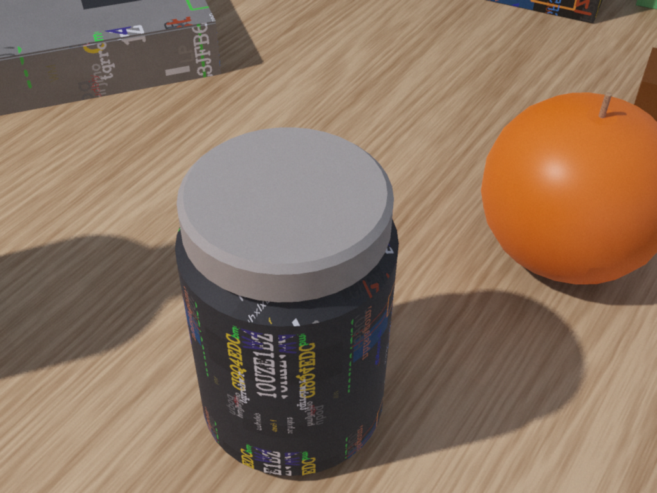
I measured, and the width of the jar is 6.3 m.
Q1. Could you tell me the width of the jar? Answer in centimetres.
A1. About 6.3 cm, going by the photo. Is 6.3 m a typo?

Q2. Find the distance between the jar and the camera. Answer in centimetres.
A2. about 21.8 cm

